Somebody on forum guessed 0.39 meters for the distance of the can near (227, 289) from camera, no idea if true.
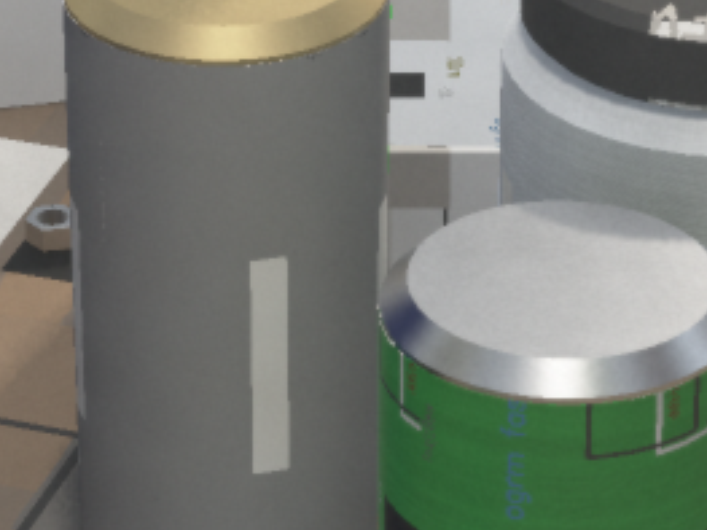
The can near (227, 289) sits 0.801 meters from the camera.
